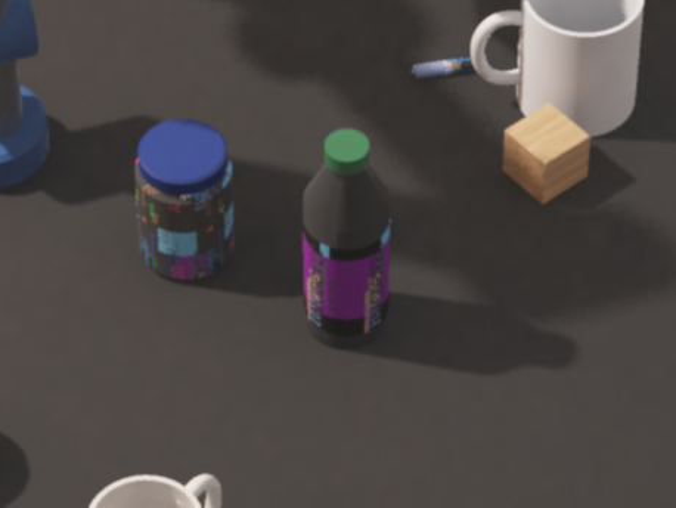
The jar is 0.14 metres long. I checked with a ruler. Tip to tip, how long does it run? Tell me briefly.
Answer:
The overall length of the jar works out to 0.14 metres.
